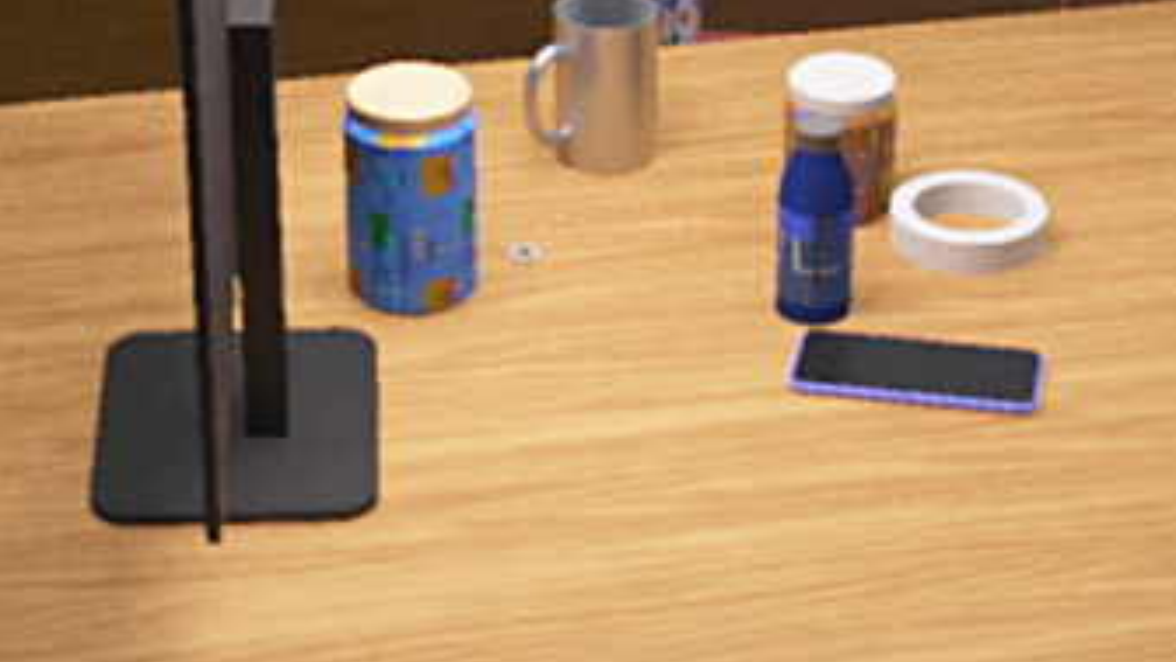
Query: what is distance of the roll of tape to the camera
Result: 249 cm.
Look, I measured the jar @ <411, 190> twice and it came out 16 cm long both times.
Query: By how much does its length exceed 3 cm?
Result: 13 cm.
